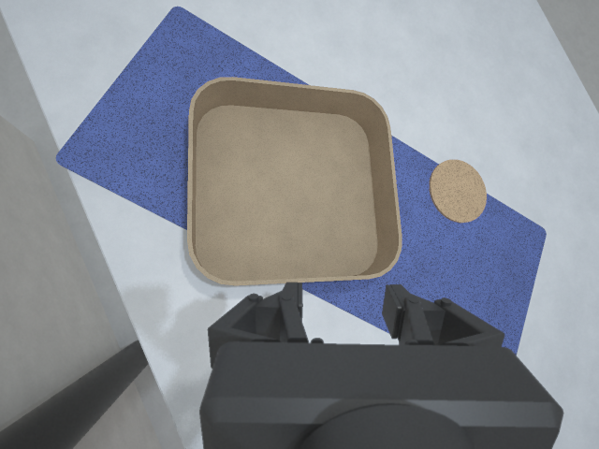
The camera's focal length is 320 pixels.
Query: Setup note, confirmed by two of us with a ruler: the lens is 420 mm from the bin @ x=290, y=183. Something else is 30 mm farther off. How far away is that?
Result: 450 mm
